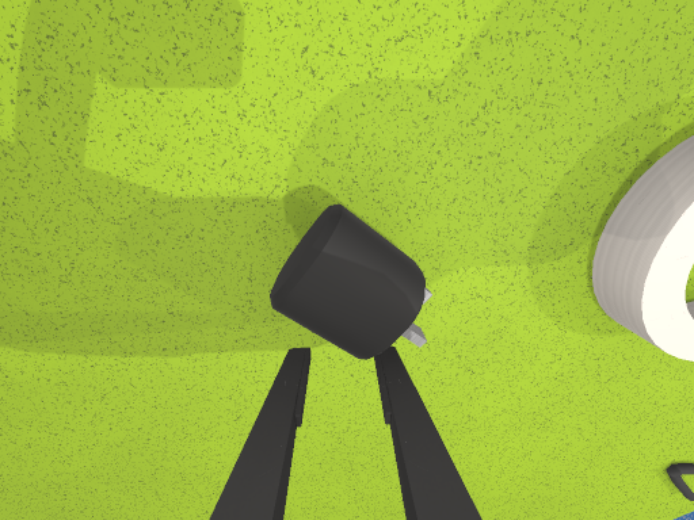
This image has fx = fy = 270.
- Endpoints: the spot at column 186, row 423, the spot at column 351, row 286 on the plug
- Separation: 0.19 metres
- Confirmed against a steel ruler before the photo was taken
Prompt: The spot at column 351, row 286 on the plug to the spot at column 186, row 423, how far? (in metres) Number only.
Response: 0.19

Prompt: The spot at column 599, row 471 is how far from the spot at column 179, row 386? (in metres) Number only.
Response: 0.366

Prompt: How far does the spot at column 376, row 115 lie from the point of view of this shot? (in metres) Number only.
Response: 0.125

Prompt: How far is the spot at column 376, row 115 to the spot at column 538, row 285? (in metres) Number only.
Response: 0.139

